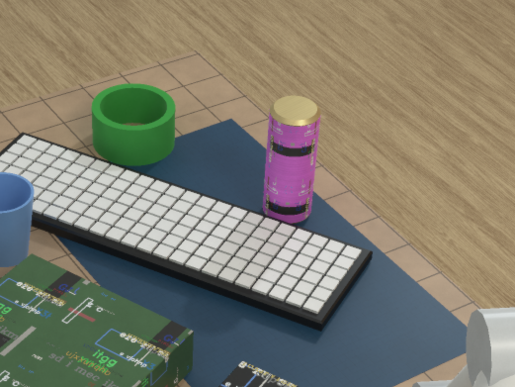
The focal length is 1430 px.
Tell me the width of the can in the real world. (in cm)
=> Roughly 5 cm
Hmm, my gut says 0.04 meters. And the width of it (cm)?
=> Roughly 5 cm
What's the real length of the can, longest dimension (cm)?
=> Roughly 14 cm
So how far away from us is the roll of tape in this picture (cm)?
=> Roughly 166 cm
